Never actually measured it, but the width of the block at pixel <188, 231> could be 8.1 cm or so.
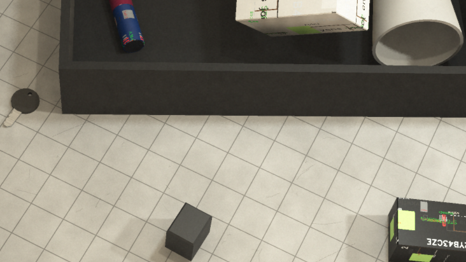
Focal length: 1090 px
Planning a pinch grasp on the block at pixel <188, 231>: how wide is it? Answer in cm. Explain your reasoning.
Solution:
Distance from the camera ≈ 92.0 cm
Opposite edges: (172, 222), (204, 240)
Size in pixels = sqrt((204 - 172)^2 + (240 - 222)^2) = 37 px
Physical size = distance from the camera * size in pixels / focal length = 92.0 * 37 / 1090 = 3.1 cm
